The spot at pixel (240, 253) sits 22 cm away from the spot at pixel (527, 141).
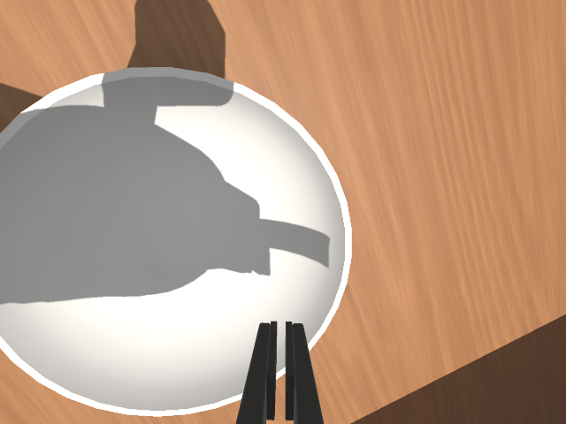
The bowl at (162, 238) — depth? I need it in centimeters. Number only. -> 19
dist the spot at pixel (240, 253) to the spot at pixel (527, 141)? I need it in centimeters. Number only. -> 22
